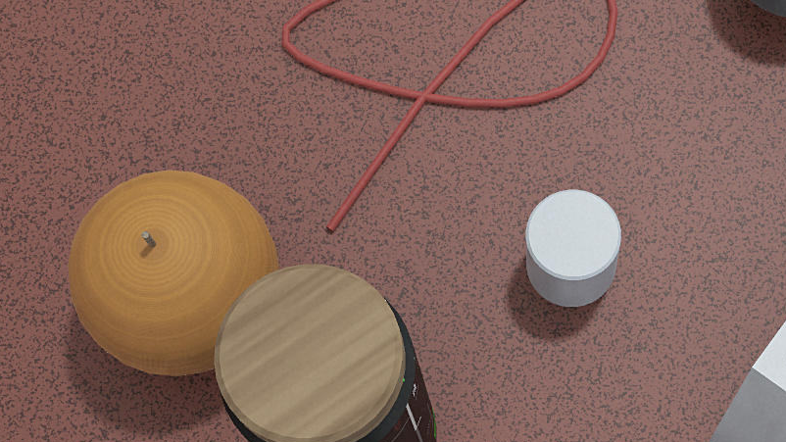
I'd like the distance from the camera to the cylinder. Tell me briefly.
About 22.1 in.
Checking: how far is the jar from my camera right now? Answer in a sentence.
Its depth is about 17.7 in.
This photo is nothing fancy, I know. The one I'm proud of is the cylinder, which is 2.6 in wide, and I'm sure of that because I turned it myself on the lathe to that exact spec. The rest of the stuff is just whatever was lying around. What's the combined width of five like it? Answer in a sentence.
Going by the figure you gave, it's 13 in.
